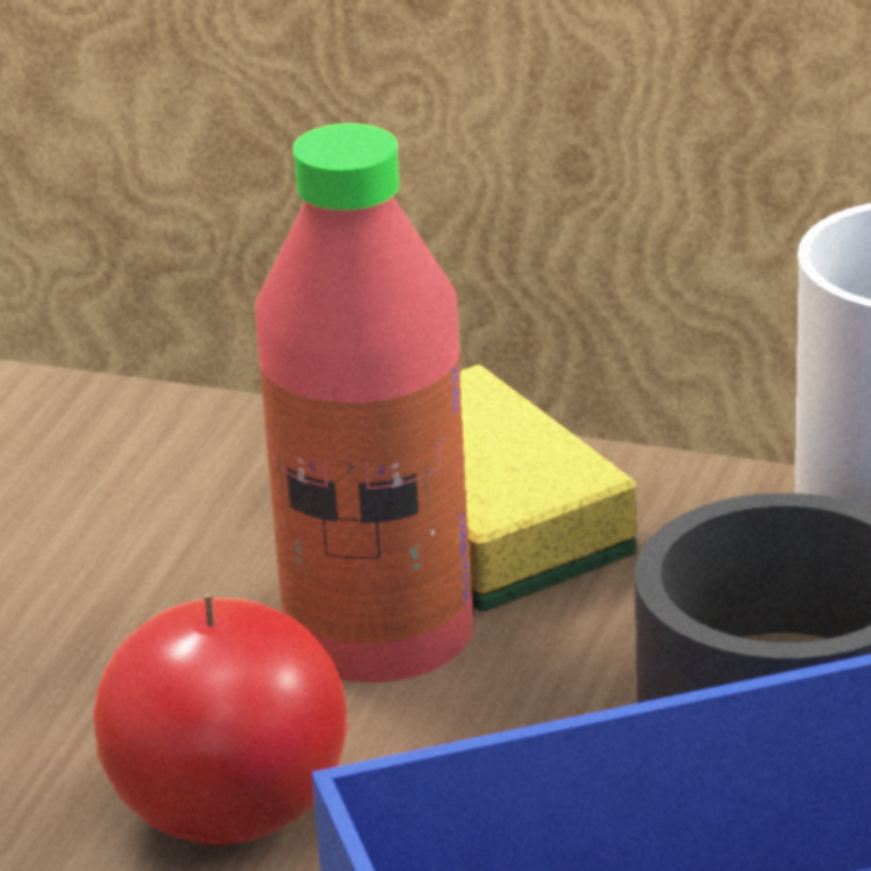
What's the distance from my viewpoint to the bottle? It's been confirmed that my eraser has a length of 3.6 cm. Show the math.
Physical size ≈ 17.6 cm
Opposite edges: (342, 124), (382, 681)
Apparent size = sqrt((382 - 342)^2 + (681 - 124)^2) = 558 px
Focal length ≈ 3330 px
Depth = focal length * physical size / apparent size = 3330 * 17.6 / 558 = 105.0 cm
